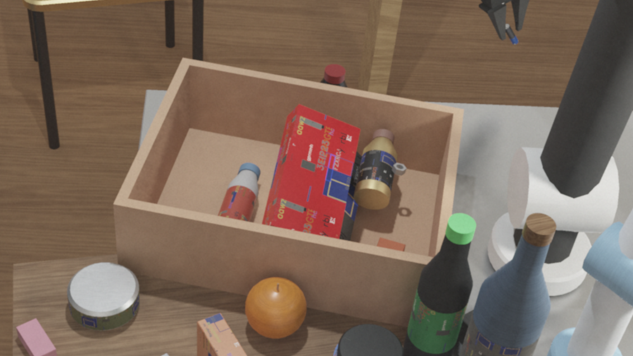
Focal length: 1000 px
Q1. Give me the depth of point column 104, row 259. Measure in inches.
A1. Depth: 50.7 inches.

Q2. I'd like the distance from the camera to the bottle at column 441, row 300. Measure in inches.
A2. The bottle at column 441, row 300 sits about 43.6 inches away.

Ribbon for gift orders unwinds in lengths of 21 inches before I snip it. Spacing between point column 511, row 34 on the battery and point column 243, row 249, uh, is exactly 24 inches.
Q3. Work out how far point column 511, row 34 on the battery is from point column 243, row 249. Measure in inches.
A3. Based on your figure, 24 inches.

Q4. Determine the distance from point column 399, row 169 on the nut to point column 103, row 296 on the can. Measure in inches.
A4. Straight line: 16.5 inches.

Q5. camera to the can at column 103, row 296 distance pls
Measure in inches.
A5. That's 47 inches.

